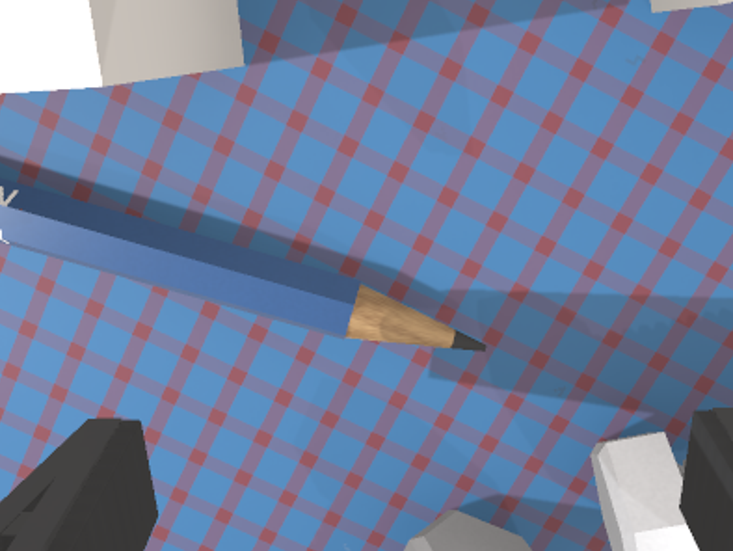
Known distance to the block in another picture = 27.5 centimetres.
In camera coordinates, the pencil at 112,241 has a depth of 11.7 centimetres.
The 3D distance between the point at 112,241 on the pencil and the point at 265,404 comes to 3.8 centimetres.
